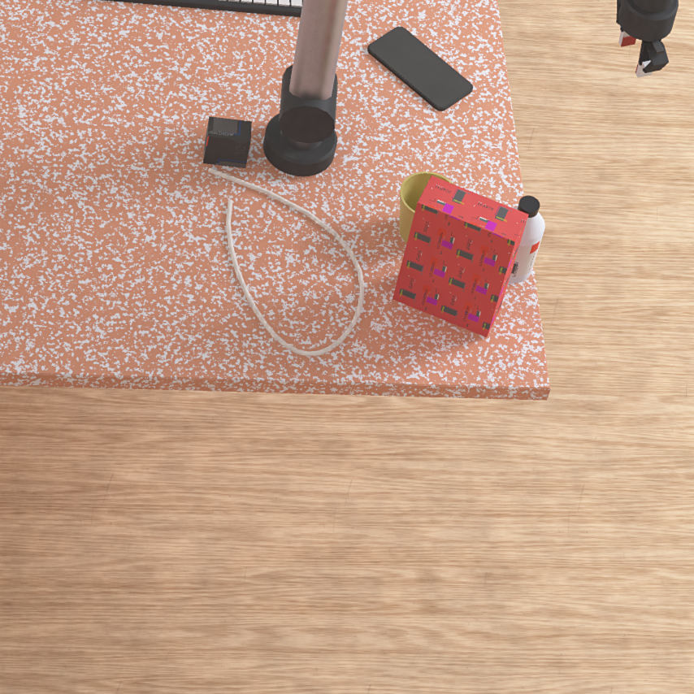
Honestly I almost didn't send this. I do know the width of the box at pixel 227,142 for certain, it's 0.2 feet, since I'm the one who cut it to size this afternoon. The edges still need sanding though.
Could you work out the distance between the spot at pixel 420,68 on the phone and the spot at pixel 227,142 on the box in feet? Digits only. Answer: 1.1
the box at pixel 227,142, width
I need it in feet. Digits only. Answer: 0.2
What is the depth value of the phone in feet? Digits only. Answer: 15.1
